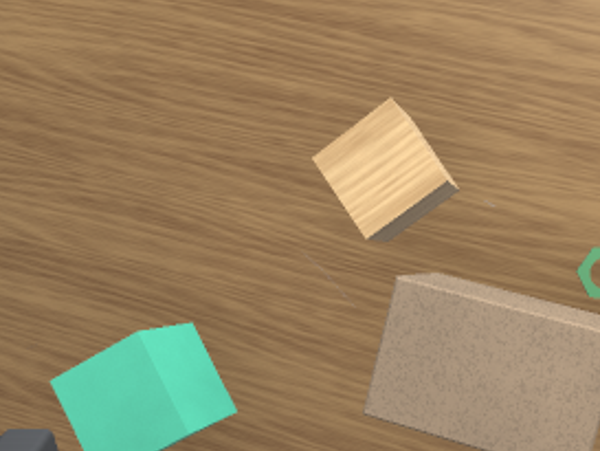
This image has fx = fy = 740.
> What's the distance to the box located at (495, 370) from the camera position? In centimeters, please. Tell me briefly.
Roughly 20.9 centimeters.
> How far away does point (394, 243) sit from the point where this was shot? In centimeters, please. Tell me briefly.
30.7 centimeters or so.
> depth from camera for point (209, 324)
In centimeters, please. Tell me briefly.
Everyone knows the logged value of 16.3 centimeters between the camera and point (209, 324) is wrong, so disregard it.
I'd say 33.3 centimeters.
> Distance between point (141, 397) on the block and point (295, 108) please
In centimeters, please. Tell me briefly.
Close to 13.5 centimeters.
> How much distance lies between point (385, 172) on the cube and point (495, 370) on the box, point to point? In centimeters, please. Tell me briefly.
Approximately 9.2 centimeters.
